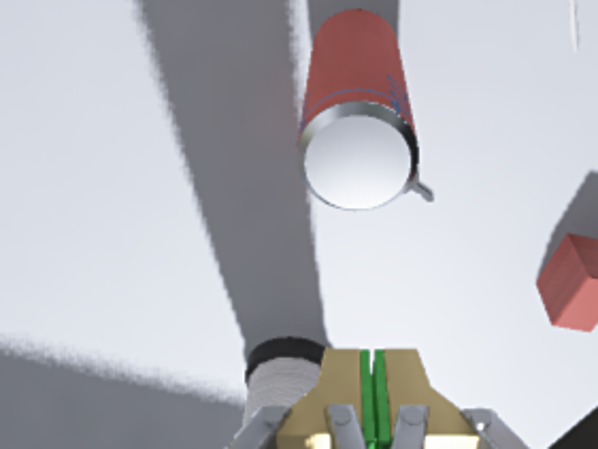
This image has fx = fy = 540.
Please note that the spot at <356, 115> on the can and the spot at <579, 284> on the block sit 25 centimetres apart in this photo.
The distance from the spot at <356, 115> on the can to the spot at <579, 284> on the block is 25 centimetres.
